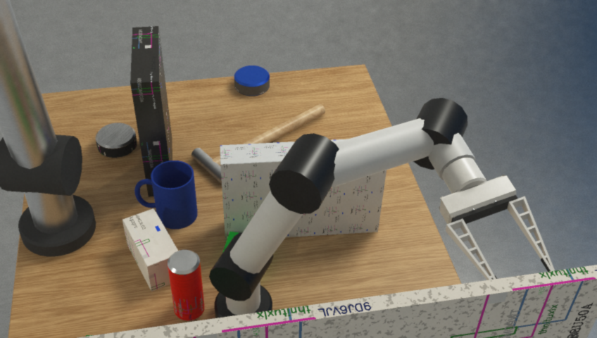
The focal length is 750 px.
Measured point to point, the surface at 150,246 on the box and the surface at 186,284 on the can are 13.8 centimetres apart.
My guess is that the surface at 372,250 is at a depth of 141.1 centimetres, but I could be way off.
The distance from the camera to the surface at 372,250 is 142.5 centimetres.
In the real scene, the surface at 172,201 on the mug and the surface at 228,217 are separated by 11.1 centimetres, point to point.
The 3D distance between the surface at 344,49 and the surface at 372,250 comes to 184.3 centimetres.
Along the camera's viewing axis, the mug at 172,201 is 140 centimetres out.
